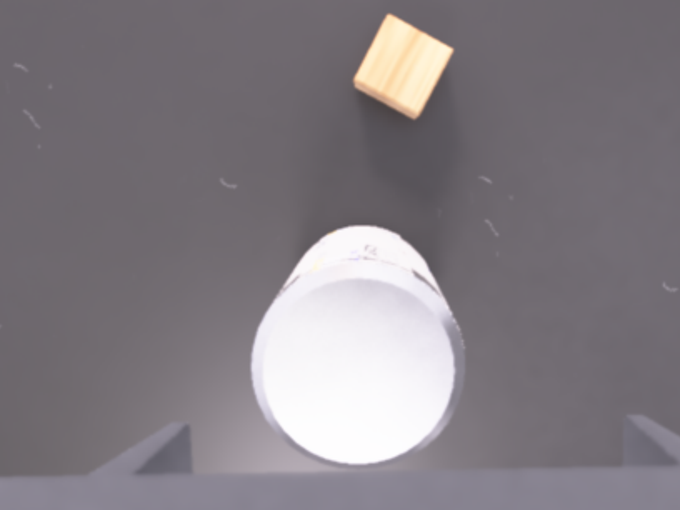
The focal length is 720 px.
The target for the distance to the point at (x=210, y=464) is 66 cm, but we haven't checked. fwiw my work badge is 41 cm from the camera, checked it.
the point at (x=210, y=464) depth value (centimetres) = 35
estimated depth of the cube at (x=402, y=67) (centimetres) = 30
